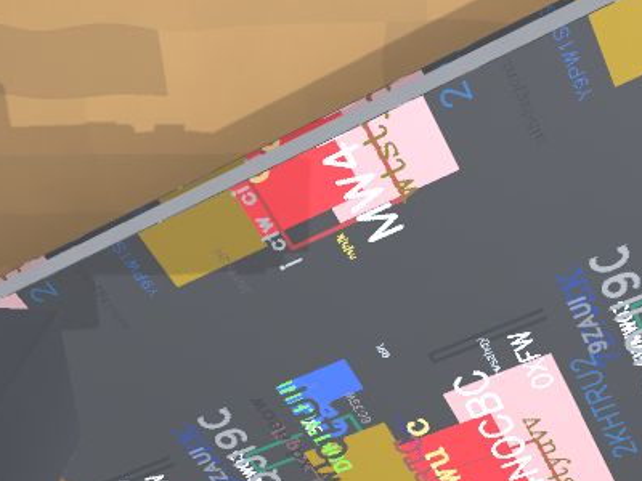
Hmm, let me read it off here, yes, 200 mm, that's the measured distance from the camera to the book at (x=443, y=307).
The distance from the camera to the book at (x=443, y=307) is 200 mm.
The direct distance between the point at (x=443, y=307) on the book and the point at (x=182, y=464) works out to 88 mm.
